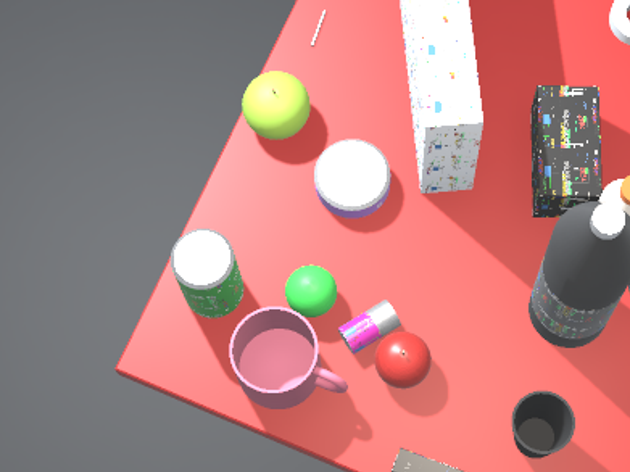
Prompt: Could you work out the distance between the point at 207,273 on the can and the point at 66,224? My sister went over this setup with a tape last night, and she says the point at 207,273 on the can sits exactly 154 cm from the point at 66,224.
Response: 154 cm

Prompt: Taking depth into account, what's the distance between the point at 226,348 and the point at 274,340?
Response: about 7 cm

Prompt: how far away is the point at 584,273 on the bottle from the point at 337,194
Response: about 48 cm

